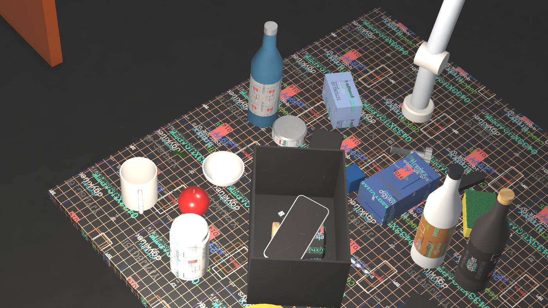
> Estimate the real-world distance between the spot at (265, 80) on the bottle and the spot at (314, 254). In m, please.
Around 0.44m.
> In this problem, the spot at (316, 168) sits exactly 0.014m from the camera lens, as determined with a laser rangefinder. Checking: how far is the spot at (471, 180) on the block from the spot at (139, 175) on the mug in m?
approx 0.78m
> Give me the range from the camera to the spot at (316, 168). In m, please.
0.014m can't be right. It looks like about 2.11m.
